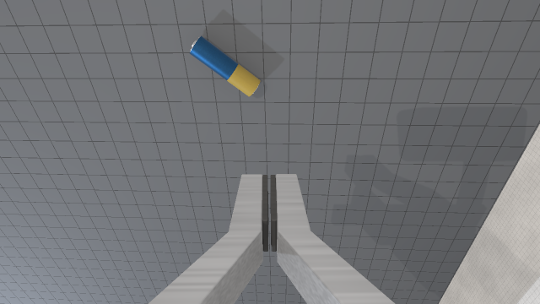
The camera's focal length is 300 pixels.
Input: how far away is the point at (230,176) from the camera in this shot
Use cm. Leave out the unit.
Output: 27.5
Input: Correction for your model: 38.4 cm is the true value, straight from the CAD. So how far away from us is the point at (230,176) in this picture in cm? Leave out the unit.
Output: 38.4
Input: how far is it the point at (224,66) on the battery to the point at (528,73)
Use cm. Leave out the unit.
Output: 29.2
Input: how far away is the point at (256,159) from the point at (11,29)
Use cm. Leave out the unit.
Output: 27.8
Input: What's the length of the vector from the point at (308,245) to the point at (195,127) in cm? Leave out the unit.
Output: 26.2
